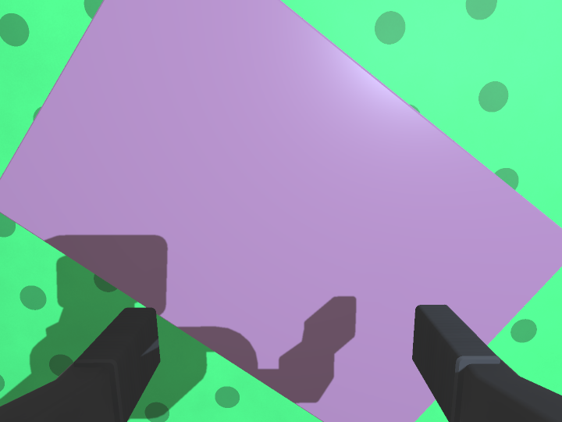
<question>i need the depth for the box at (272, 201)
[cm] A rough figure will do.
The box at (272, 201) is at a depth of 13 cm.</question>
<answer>That's 13 cm.</answer>
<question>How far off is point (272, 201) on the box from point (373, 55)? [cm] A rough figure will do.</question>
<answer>Straight line: 13 cm.</answer>
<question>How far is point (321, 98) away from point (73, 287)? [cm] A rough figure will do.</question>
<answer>Straight line: 21 cm.</answer>
